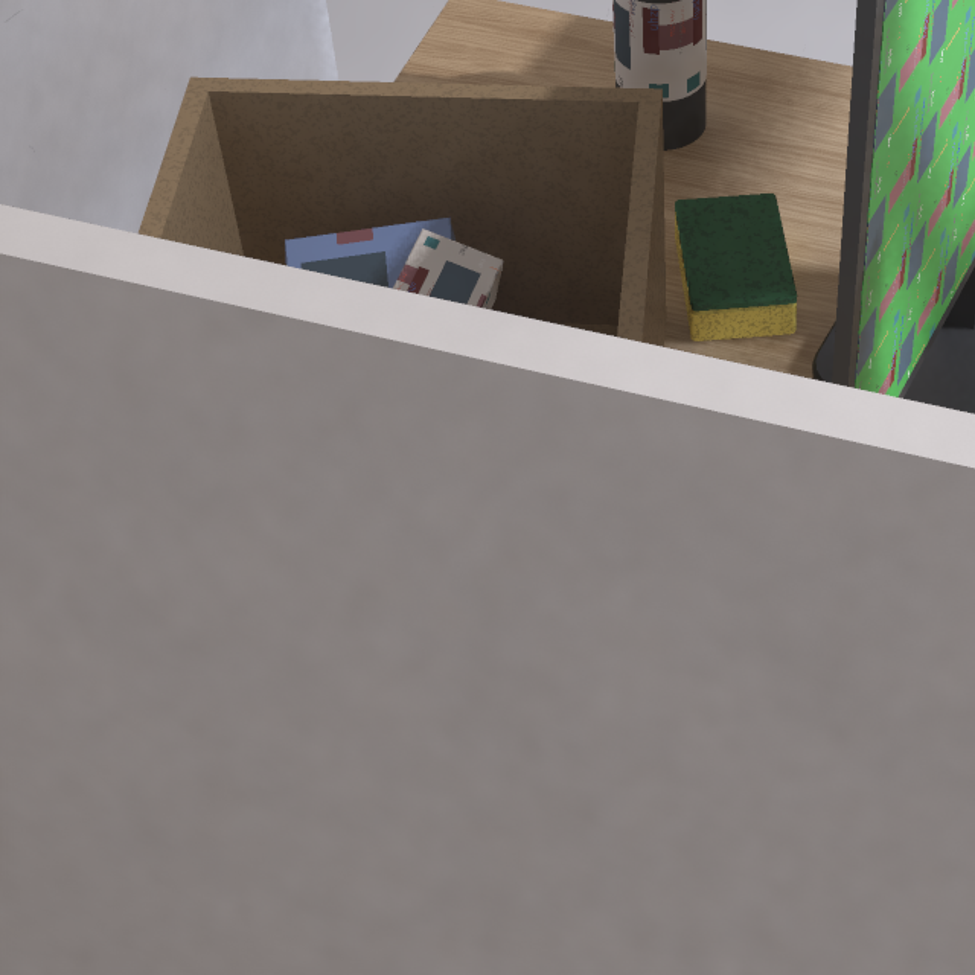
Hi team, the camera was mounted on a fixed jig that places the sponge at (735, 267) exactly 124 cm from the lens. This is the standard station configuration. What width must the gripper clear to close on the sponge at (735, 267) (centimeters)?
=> 7 cm
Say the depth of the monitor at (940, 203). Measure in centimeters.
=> 100 cm
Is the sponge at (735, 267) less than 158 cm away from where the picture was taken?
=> yep
